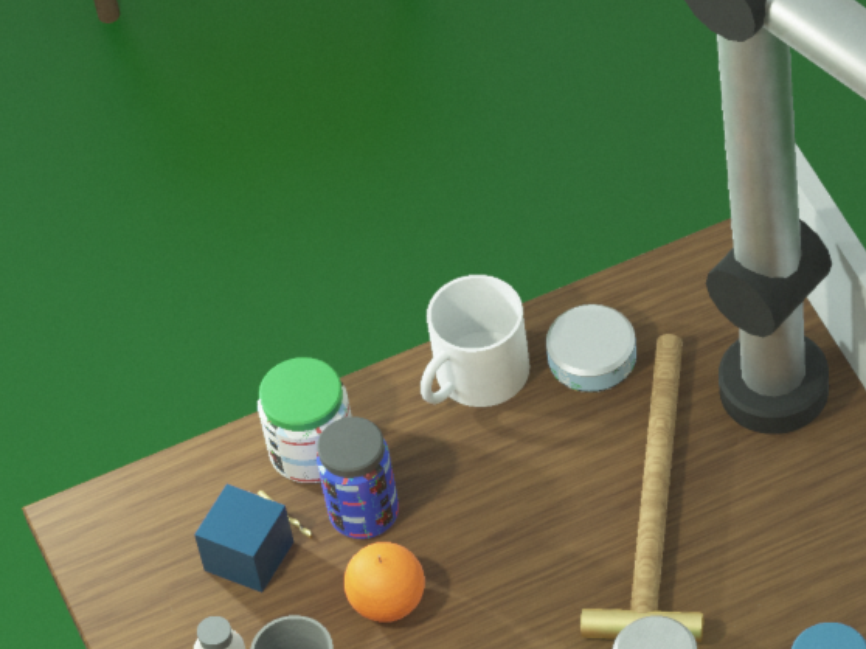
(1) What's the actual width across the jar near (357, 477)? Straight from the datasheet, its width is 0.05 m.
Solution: 0.05 m wide.
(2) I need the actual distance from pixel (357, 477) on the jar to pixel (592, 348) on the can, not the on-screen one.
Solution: I get 0.22 m.
